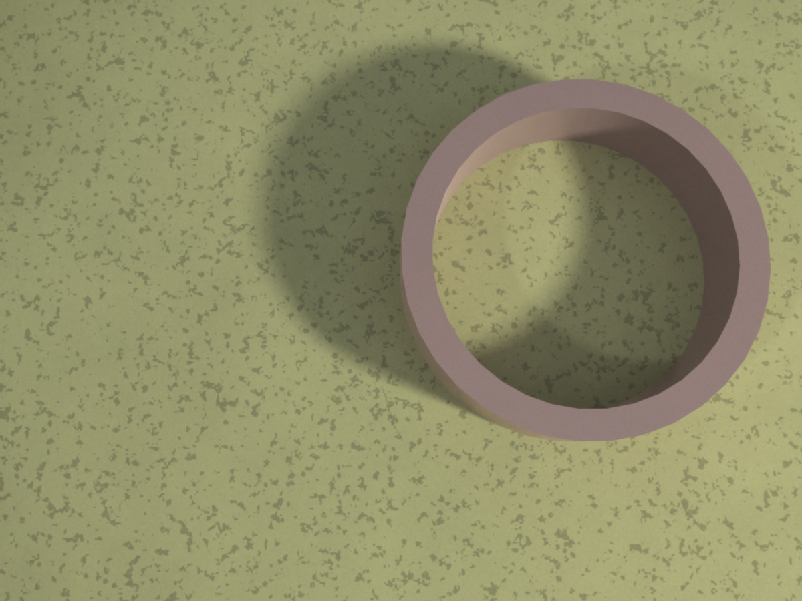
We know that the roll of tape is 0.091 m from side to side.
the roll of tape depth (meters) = 0.227
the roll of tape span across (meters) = 0.091
